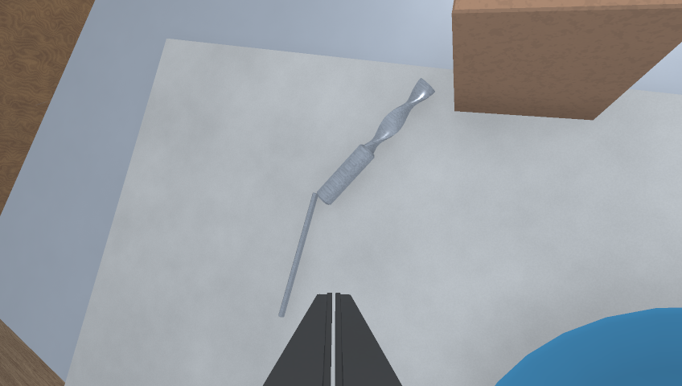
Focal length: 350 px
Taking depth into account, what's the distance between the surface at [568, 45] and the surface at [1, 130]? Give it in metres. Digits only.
0.656
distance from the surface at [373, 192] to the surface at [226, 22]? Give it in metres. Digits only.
0.186
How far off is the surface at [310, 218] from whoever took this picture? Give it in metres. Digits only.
0.232
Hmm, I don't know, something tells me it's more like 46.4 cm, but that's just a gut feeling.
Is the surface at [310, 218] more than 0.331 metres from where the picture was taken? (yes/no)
No.
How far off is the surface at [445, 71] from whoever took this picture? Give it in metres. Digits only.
0.219
